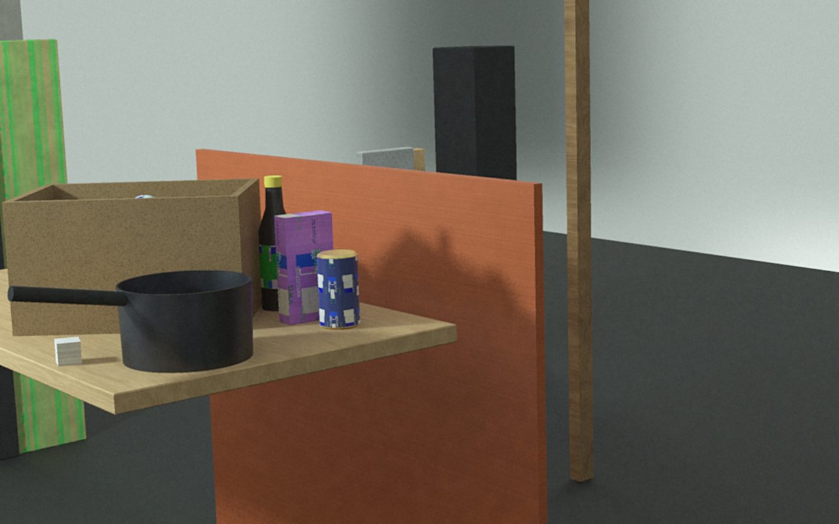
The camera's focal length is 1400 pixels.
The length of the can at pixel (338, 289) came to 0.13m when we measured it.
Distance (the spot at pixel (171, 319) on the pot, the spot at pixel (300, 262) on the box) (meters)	0.36
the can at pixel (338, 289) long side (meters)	0.13
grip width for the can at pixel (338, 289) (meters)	0.06
